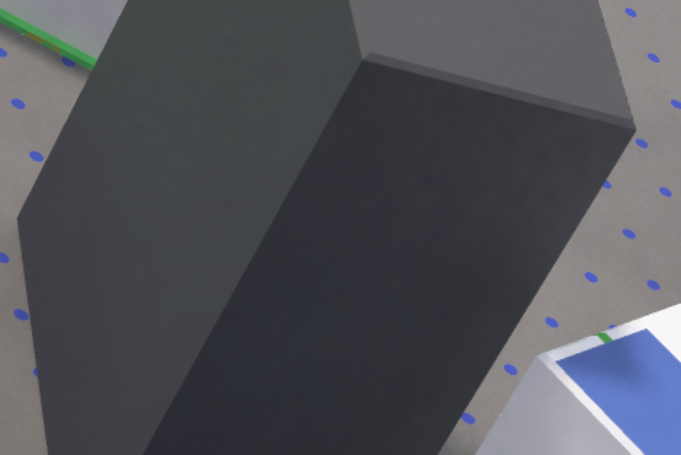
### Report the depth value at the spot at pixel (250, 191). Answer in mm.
560 millimetres.

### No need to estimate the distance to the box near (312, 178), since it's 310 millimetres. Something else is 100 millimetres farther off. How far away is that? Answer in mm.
410 millimetres.

